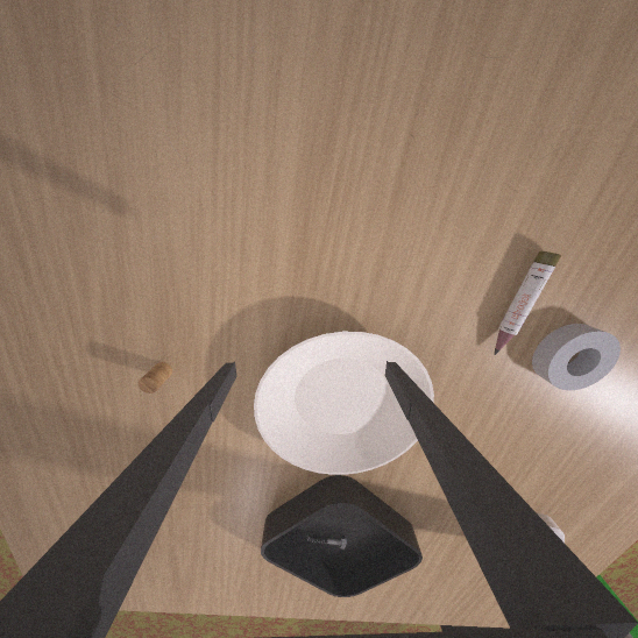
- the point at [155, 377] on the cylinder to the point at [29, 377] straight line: 147 mm
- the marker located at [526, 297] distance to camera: 219 mm
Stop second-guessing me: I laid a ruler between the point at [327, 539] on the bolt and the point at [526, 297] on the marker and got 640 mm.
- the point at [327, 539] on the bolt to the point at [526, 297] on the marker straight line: 640 mm
